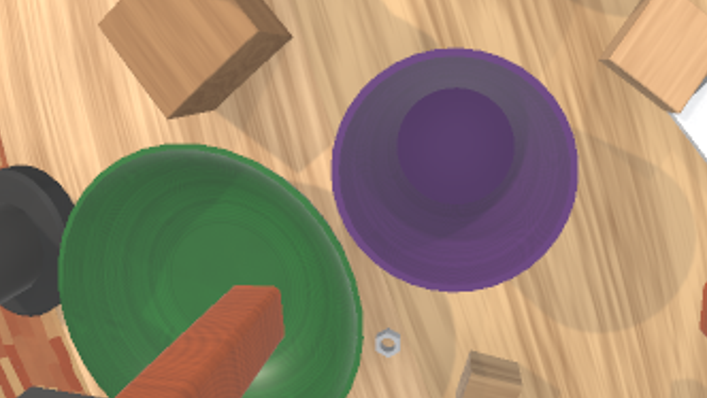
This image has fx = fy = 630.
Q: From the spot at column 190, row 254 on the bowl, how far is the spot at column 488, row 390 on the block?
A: roughly 6.9 inches
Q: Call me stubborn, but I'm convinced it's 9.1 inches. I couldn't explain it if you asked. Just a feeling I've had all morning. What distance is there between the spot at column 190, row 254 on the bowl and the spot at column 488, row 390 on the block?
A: roughly 6.9 inches
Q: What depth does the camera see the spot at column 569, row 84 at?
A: roughly 11.5 inches
